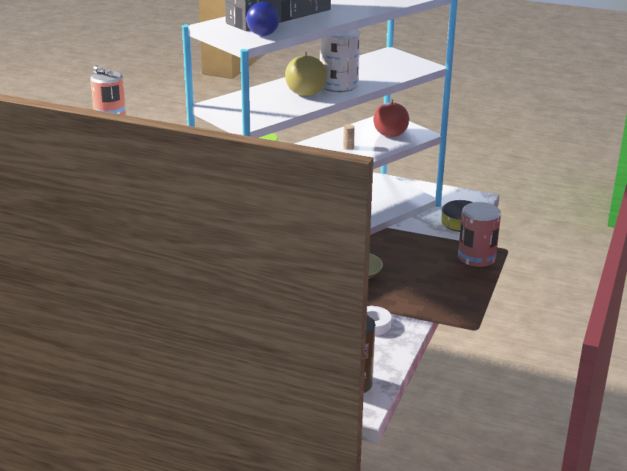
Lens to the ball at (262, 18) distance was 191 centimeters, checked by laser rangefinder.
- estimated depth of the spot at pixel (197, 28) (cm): 199
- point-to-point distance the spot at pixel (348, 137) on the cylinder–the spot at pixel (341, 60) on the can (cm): 22
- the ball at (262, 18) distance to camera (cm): 191
